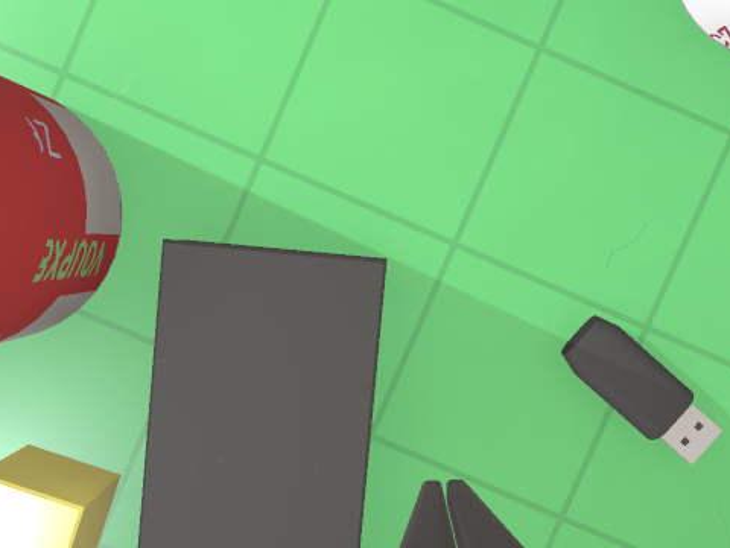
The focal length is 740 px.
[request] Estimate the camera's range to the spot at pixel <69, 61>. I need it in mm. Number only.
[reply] 196
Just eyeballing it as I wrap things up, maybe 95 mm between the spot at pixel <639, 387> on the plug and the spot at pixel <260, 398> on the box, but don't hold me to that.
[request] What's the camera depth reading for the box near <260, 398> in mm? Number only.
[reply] 176
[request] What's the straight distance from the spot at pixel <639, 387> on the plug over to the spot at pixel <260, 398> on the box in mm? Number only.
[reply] 96
